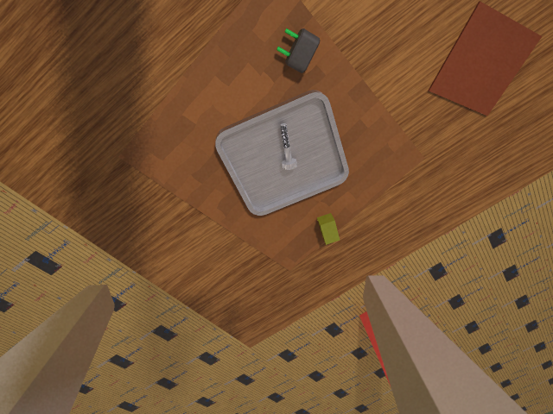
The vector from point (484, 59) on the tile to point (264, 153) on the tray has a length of 29.2 cm.
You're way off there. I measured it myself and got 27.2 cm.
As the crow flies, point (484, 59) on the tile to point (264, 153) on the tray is 27.2 cm.
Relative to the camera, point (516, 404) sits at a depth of 6.2 cm.
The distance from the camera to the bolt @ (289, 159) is 37.3 cm.
